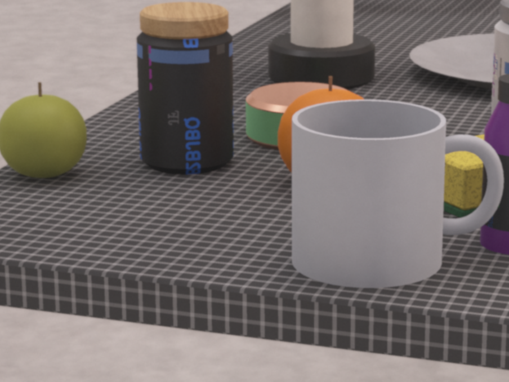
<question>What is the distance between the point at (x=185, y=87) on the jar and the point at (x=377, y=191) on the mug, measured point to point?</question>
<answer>25 centimetres</answer>
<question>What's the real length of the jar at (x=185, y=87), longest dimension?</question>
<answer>12.5 centimetres</answer>
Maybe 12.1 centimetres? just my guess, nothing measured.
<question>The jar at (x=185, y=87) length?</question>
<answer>12.5 centimetres</answer>
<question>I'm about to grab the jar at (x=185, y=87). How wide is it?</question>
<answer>6.7 centimetres</answer>
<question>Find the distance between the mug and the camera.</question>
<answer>89.2 centimetres</answer>
